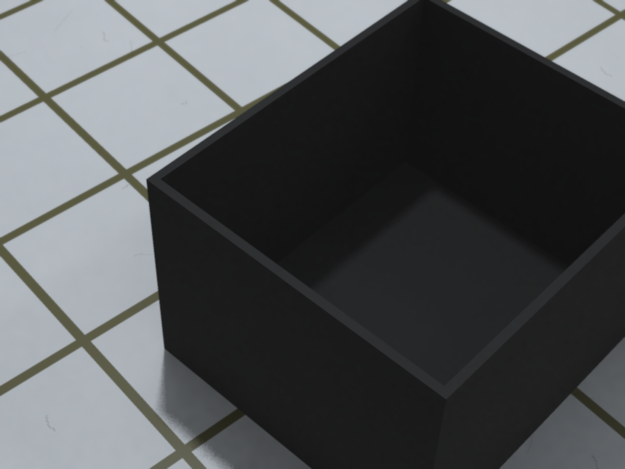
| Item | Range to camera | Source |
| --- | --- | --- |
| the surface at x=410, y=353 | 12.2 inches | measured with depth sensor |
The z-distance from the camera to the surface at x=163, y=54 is 15.3 inches.
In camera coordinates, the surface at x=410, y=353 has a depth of 12.2 inches.
